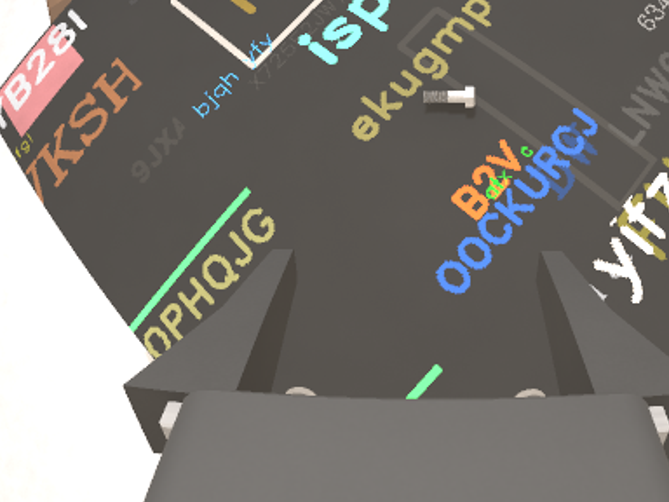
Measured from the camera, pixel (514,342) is 194 mm away.
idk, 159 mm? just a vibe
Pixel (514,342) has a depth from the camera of 194 mm.
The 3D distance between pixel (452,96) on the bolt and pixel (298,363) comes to 117 mm.
